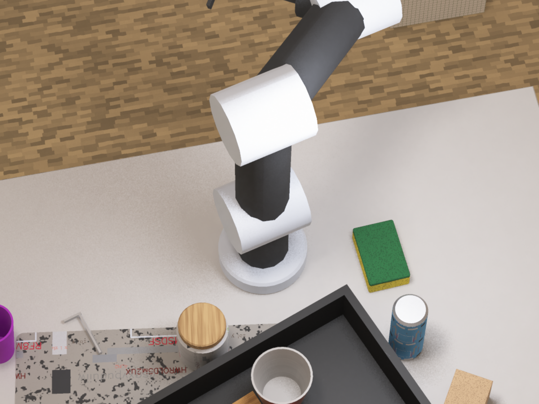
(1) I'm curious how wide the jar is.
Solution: 0.08 m
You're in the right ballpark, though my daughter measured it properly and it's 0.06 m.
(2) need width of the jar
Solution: 0.06 m
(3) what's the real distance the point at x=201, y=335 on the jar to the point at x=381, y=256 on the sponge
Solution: 0.23 m
